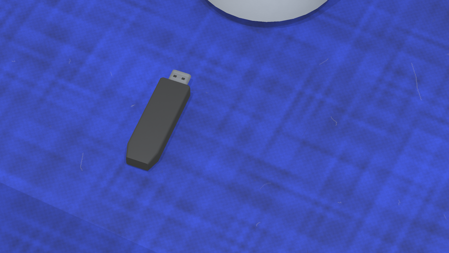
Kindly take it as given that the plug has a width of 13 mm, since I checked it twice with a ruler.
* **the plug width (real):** 13 mm
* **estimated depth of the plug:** 601 mm
